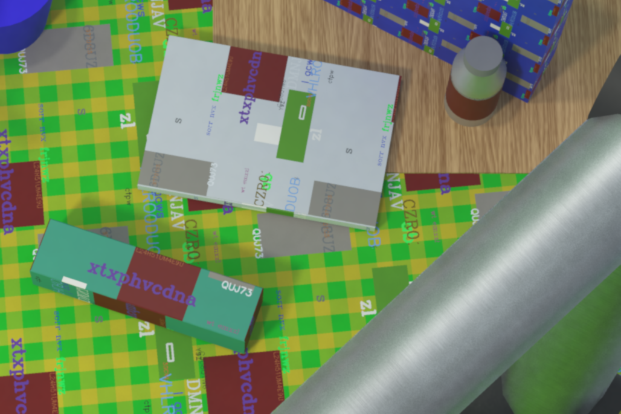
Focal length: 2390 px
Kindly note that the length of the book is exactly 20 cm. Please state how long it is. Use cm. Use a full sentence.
The true length of the book, not its pixel size, is 20 cm.

